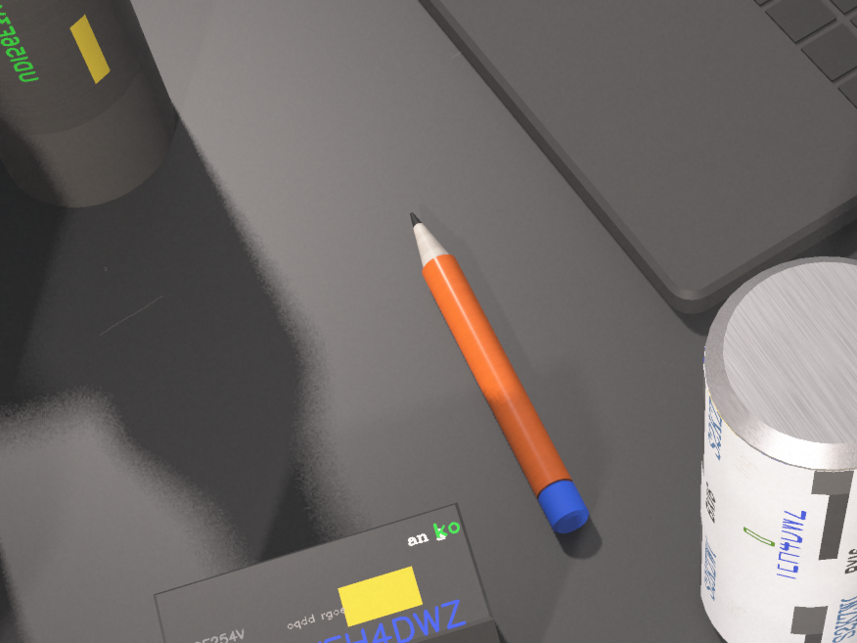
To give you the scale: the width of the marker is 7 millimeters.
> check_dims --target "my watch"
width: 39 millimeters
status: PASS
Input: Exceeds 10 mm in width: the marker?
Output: no
